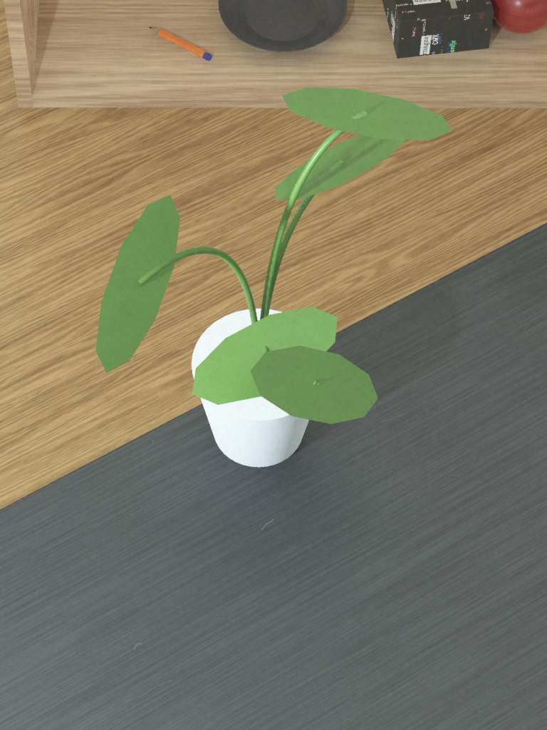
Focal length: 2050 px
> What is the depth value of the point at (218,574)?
126.1 centimeters
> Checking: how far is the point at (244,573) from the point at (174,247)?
26.6 centimeters
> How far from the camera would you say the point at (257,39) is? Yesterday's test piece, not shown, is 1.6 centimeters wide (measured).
244.9 centimeters
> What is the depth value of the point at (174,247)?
108 centimeters
